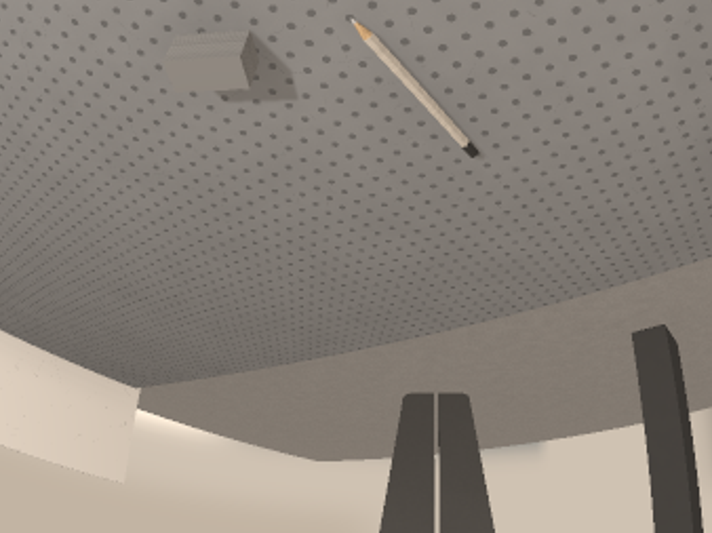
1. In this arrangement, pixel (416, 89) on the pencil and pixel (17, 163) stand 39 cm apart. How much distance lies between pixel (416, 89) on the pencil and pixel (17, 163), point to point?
39 cm
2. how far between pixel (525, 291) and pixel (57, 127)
roughly 49.8 cm
